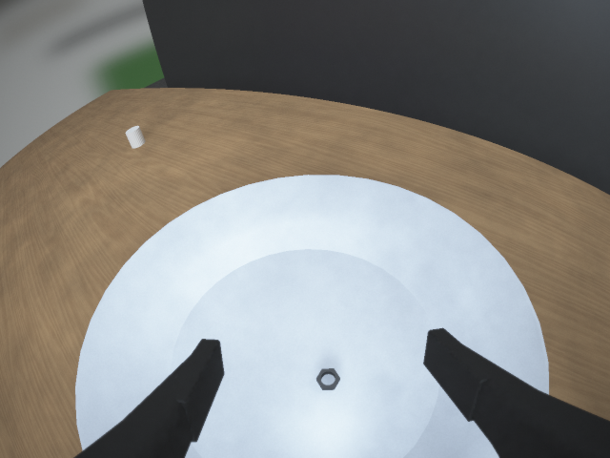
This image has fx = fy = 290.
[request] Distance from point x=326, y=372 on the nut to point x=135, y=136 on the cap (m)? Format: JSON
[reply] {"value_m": 0.367}
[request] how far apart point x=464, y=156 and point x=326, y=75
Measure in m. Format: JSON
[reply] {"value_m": 0.432}
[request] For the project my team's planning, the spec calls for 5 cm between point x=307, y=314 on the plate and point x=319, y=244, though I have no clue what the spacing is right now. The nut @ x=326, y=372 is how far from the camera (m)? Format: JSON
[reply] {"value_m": 0.123}
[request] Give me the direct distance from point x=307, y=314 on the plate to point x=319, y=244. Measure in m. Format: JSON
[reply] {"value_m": 0.049}
